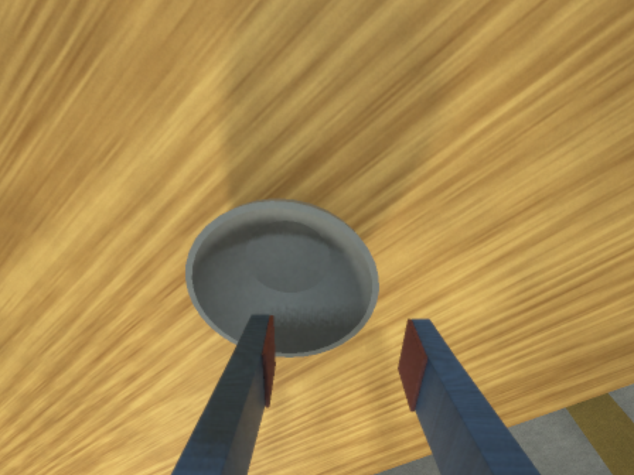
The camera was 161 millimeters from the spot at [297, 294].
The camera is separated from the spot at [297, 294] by 161 millimeters.
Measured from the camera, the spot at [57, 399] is 218 millimeters away.
